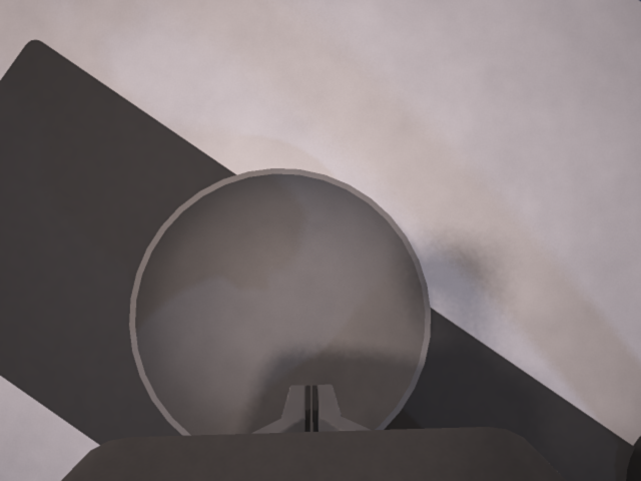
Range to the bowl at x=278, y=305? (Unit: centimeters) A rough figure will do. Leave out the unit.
21
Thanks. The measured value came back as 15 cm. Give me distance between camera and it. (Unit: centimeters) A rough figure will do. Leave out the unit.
15
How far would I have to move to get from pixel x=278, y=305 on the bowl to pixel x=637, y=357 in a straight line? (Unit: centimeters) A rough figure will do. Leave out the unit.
18
